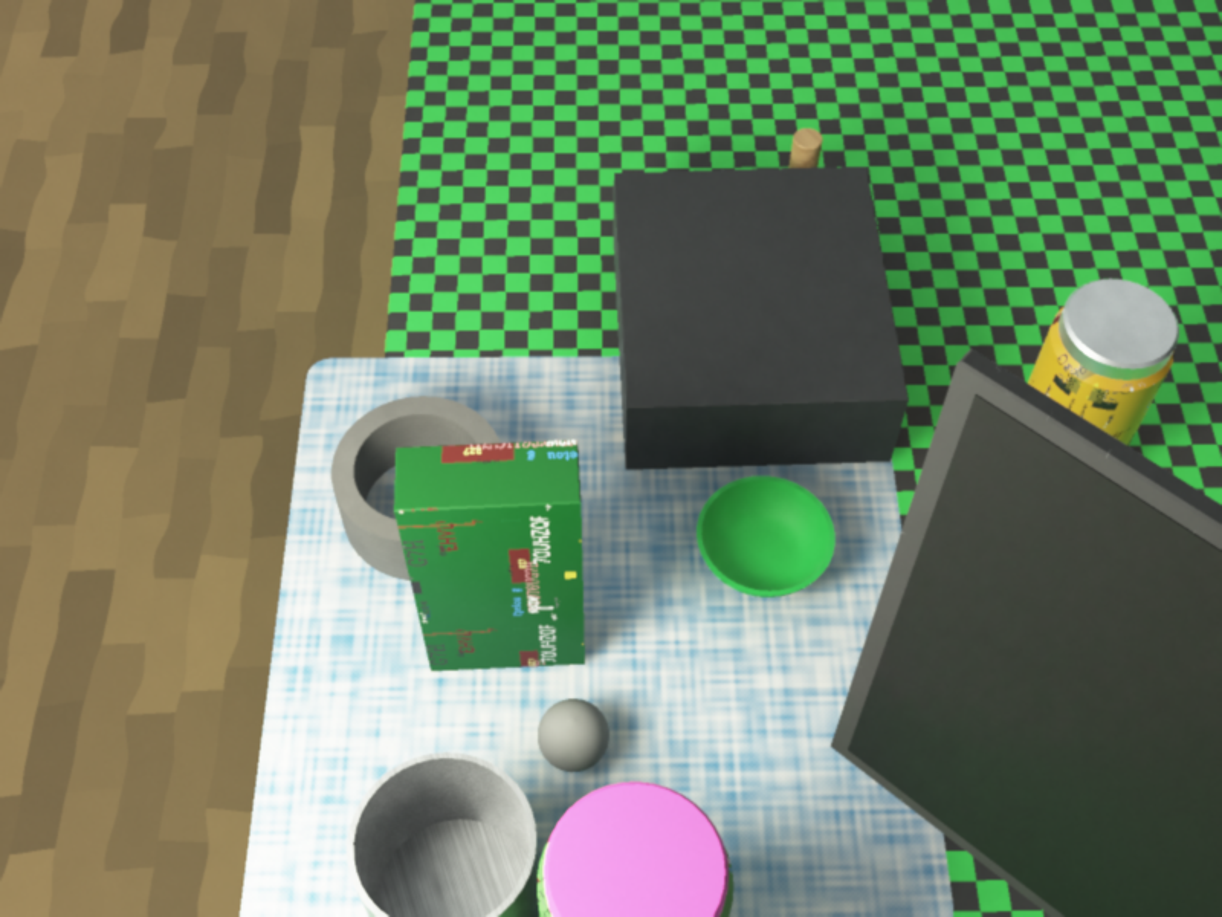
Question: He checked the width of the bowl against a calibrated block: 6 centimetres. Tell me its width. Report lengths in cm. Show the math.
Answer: True size = 6.0 cm (from the question)
No estimate is needed, so the answer is 6.0 cm.
